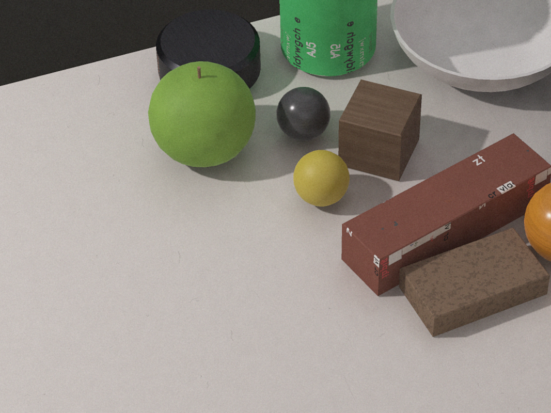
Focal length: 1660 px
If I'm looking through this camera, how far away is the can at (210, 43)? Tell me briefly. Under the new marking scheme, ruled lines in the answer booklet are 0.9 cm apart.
Looks like 135.2 cm.
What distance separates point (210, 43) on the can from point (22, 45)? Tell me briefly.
I get 51.5 cm.
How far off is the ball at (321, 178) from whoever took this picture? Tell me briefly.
That's 124.1 cm.
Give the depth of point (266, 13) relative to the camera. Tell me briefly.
It's about 191 cm away.
